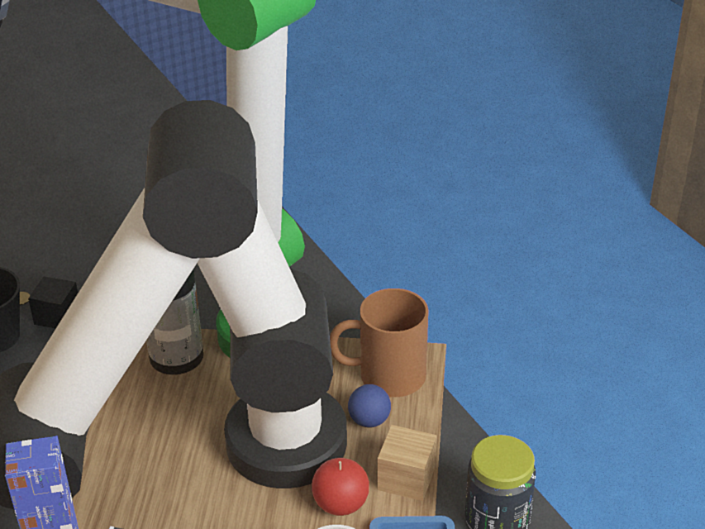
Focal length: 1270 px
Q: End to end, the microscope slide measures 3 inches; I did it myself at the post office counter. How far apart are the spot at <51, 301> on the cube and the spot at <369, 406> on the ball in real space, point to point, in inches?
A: 16.8 inches
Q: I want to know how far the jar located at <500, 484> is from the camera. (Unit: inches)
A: Somewhere near 49.5 inches.
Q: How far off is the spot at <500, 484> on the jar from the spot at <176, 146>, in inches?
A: That's roughly 18 inches.
